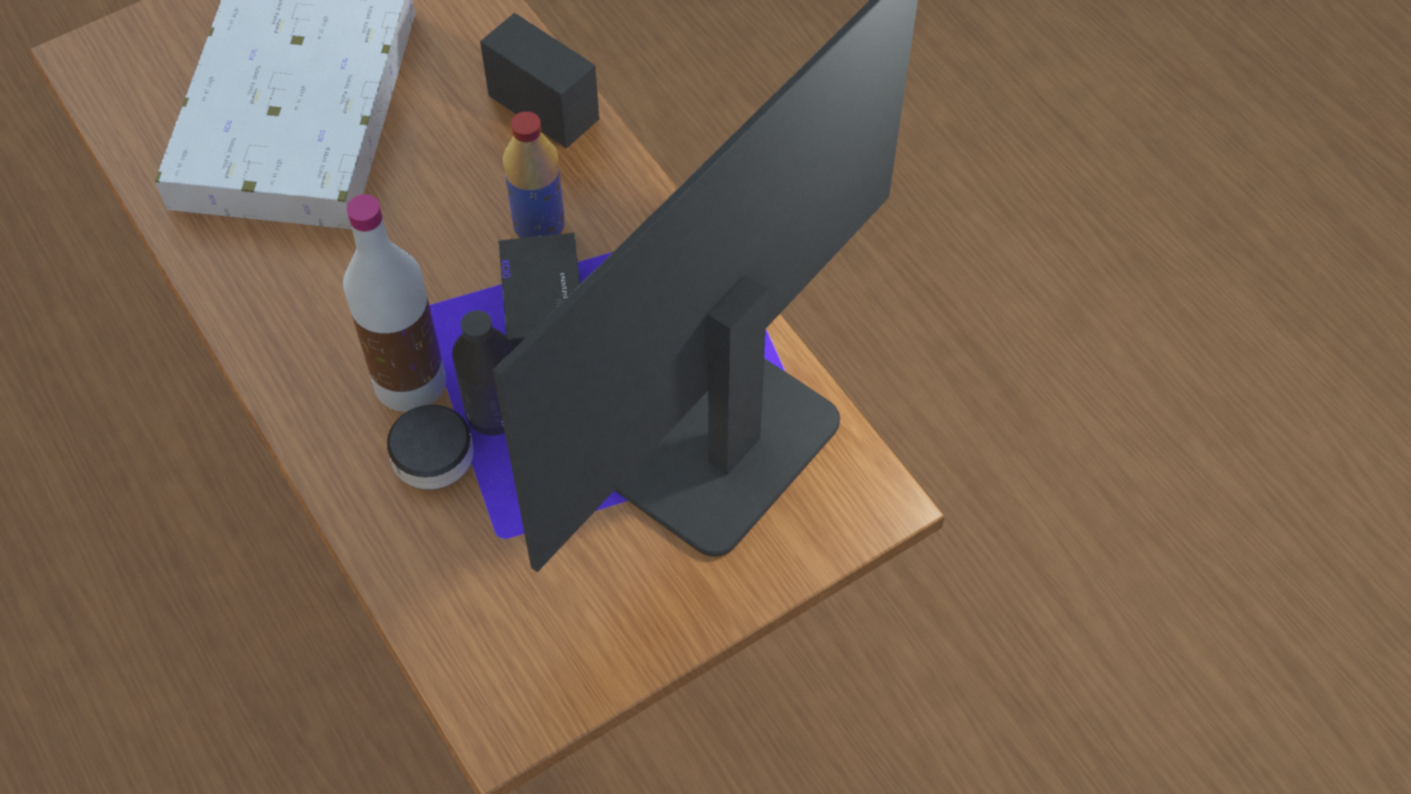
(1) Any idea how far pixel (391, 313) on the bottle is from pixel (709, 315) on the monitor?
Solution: about 0.33 metres
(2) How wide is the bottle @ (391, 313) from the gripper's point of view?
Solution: about 0.07 metres
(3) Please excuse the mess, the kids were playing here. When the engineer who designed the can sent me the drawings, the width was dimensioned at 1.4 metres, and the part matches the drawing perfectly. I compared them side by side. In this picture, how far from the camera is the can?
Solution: about 1.79 metres
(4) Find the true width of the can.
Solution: Roughly 0.08 metres. The 1.4 metres figure must have the wrong number or unit.
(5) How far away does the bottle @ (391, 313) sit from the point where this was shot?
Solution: about 1.7 metres
